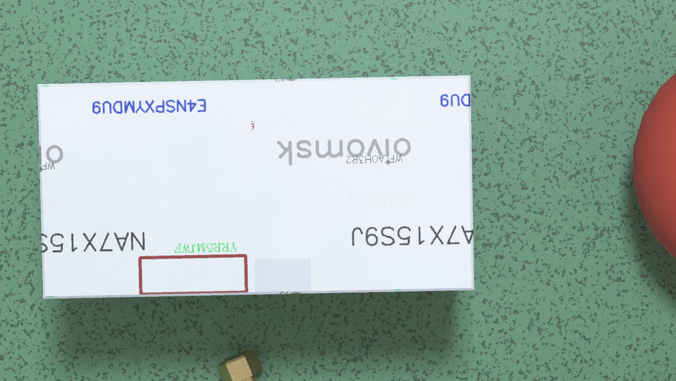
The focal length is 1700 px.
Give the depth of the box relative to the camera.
Approximately 20.5 in.
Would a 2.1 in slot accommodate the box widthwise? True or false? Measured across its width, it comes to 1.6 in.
True.
